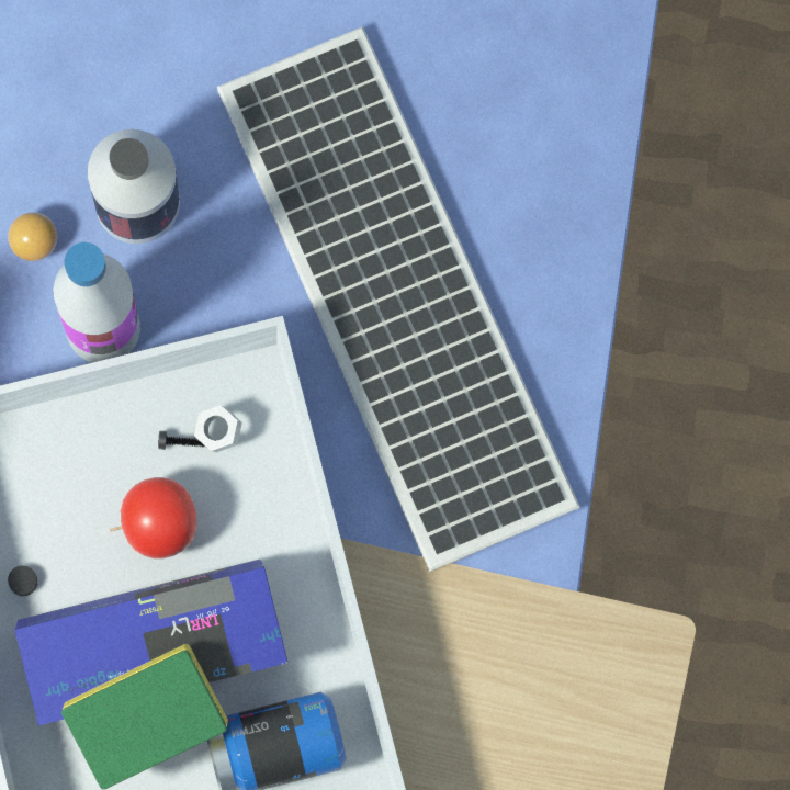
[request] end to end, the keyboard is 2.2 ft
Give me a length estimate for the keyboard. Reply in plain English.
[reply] The overall length of the keyboard works out to 2.2 ft.
